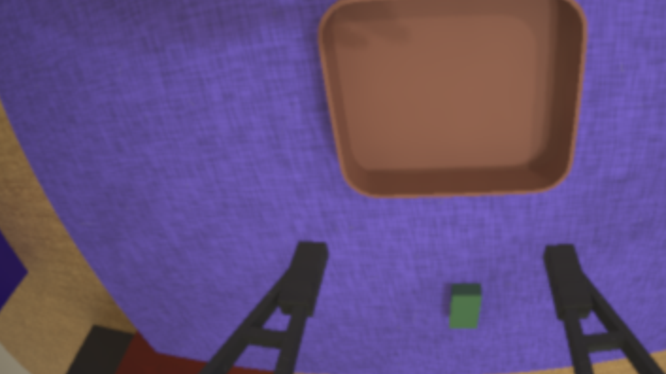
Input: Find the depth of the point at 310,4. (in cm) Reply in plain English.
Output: The point at 310,4 sits 23 cm from the camera.
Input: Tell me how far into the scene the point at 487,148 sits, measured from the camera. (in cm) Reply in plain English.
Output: Seen from the camera, the point at 487,148 lies at a depth of 25.6 cm.
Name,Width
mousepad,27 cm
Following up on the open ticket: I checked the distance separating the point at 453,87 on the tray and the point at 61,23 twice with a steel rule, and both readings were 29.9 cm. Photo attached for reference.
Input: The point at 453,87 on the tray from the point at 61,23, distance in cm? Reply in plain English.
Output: Measured in 3D, the distance from the point at 453,87 on the tray to the point at 61,23 is 29.9 cm.
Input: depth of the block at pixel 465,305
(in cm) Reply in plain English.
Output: The z-distance from the camera to the block at pixel 465,305 is 33.6 cm.
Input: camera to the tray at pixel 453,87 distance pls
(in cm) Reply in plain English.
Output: The z-distance from the camera to the tray at pixel 453,87 is 23.7 cm.
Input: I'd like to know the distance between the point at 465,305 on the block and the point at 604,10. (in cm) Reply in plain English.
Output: The point at 465,305 on the block and the point at 604,10 are 25.1 cm apart.
